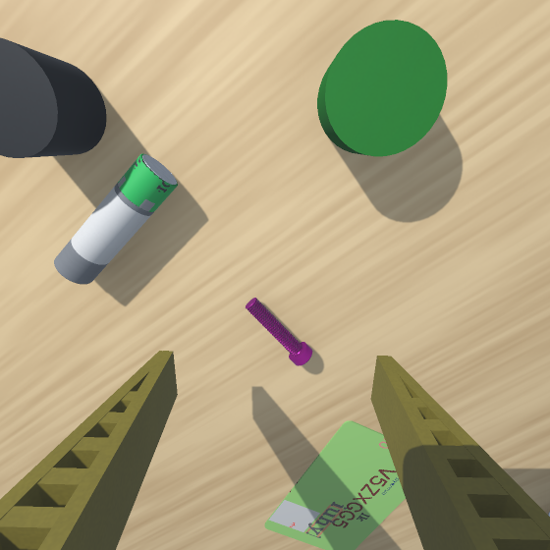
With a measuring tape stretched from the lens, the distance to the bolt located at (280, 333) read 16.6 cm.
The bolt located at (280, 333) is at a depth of 16.6 cm.
